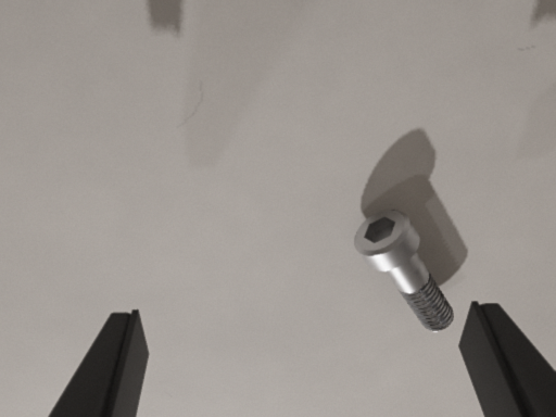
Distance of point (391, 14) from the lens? 132 mm
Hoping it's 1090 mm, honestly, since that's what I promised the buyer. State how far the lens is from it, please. 132 mm
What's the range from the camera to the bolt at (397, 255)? 155 mm
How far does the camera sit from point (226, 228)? 171 mm
